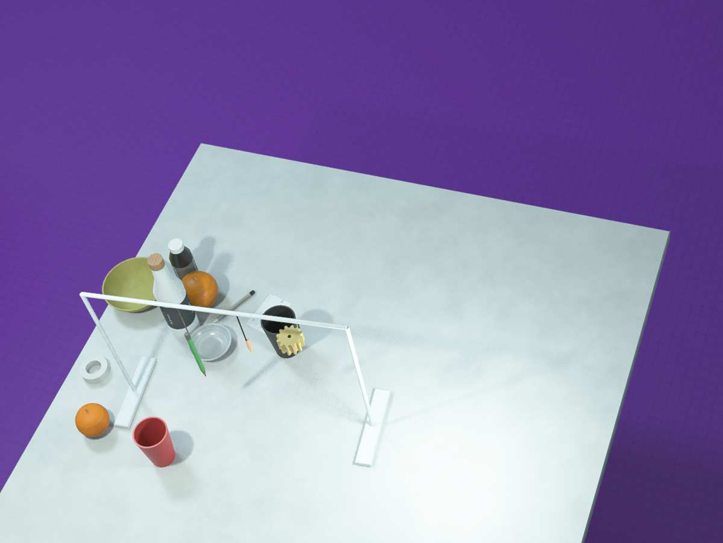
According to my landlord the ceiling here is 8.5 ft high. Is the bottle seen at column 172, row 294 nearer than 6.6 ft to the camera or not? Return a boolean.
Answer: False
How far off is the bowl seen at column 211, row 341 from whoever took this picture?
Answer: 8.1 ft.
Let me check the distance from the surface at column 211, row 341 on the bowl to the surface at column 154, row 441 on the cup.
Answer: 0.8 ft.
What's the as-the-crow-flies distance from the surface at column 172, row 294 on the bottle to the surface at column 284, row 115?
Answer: 5.3 ft.
